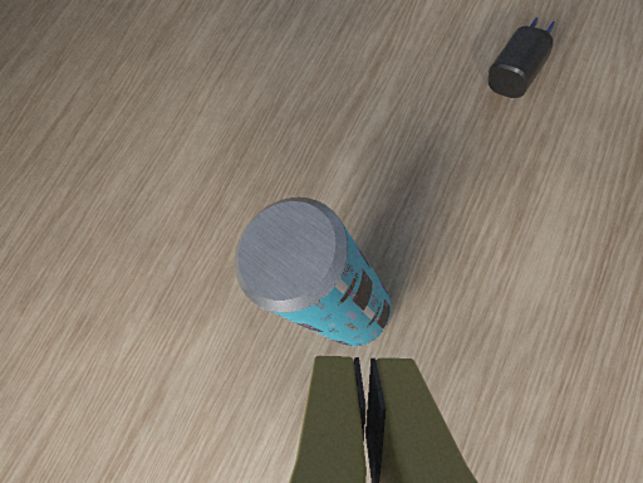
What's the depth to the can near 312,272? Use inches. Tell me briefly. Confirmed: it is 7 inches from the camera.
Based on your figure, 7 inches.
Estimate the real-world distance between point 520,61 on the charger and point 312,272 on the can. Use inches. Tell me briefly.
10 inches
